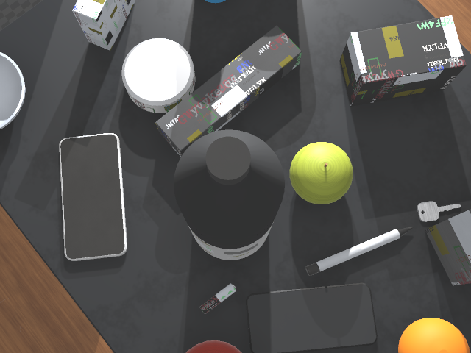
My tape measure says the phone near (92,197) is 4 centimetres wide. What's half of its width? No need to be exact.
2 centimetres.
